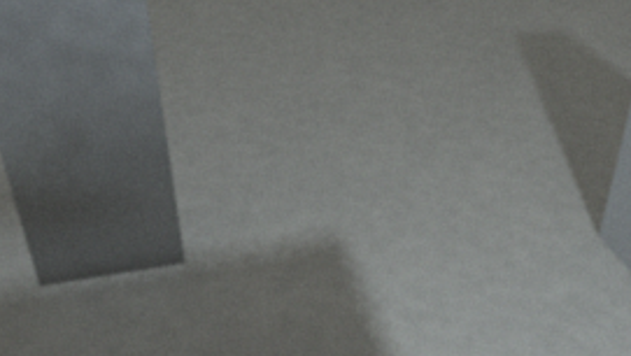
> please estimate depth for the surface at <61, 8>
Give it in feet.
~5.2 ft
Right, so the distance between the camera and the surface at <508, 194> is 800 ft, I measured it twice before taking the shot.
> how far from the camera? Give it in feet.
That 800 ft doesn't fit this picture. I'd estimate 7.4 ft.
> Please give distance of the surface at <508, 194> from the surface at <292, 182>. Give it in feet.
~2.4 ft
